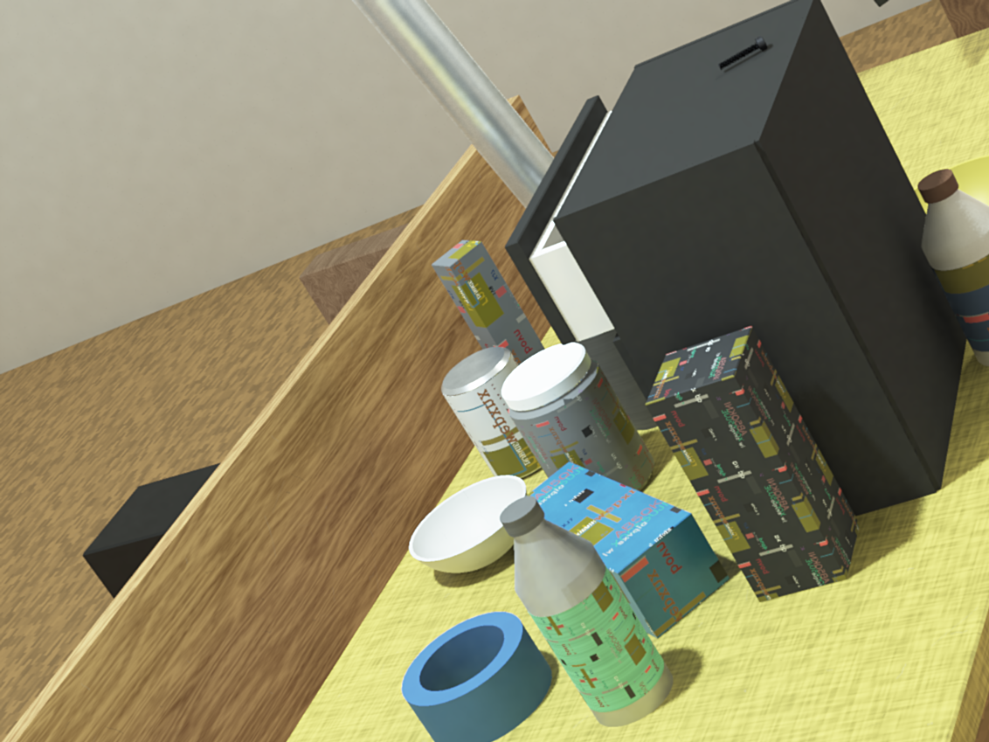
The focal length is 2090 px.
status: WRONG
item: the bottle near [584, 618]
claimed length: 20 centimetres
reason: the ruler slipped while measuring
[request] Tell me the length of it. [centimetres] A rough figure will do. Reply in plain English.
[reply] It's 19 centimetres long.
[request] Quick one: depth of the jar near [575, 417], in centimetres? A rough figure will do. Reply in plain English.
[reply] 177 centimetres from the camera.
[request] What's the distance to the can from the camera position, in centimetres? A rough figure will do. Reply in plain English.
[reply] It's about 192 centimetres away.
